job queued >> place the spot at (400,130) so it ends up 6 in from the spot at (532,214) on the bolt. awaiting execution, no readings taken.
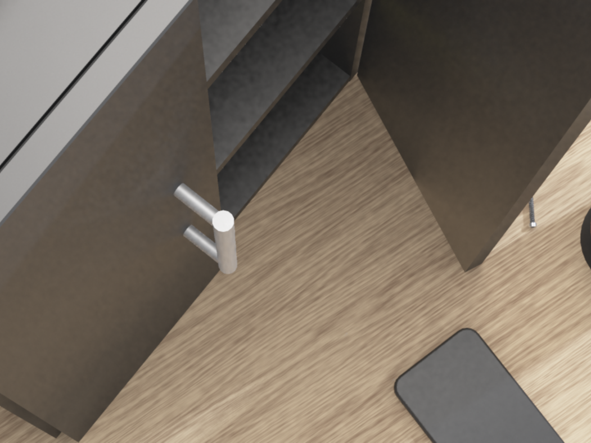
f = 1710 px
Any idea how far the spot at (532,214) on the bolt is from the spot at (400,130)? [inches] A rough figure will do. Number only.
5
